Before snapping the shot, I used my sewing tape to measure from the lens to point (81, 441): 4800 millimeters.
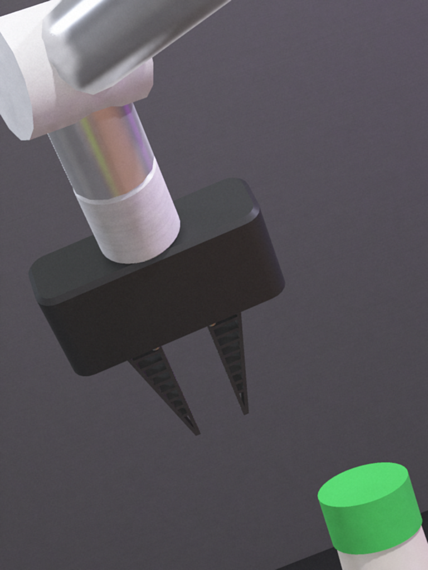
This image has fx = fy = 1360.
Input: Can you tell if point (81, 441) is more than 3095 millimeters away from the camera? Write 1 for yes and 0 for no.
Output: 1
